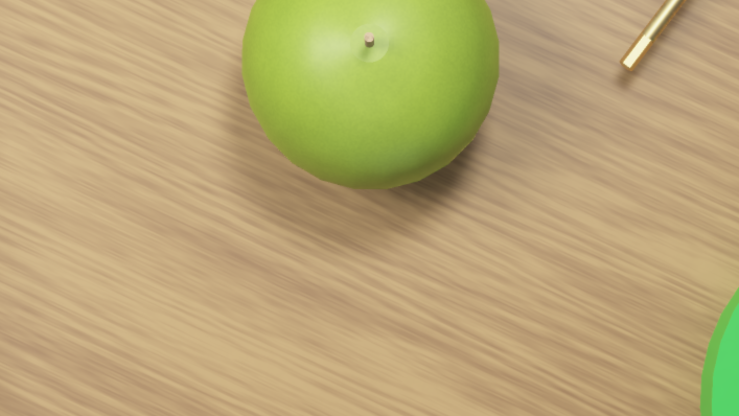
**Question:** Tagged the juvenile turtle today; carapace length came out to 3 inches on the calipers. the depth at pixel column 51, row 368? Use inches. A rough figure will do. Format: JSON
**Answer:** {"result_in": 26}

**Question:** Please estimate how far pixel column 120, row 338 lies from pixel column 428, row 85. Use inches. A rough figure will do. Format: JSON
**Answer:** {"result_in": 5}

